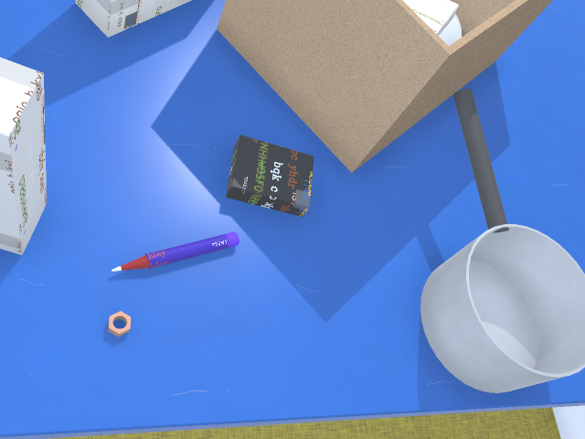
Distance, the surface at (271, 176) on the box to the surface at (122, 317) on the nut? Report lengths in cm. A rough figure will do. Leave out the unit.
22
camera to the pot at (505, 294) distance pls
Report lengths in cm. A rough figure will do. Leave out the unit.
73
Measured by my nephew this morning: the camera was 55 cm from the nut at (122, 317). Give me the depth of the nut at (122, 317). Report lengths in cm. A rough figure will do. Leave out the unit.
55
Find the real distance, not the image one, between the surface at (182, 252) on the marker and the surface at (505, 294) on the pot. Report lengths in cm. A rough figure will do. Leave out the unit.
40
